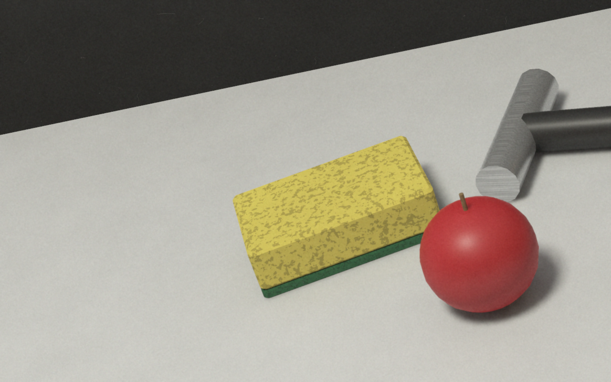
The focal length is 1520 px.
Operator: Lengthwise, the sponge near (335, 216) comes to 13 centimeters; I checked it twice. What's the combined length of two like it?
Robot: 26 centimeters
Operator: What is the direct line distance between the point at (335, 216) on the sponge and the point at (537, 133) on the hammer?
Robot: roughly 16 centimeters
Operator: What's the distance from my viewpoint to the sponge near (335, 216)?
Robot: roughly 101 centimeters
